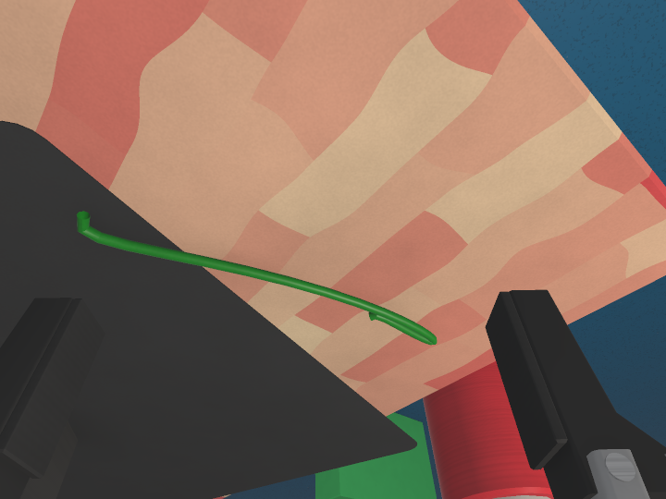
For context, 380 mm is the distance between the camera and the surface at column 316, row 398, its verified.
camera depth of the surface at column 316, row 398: 380 mm
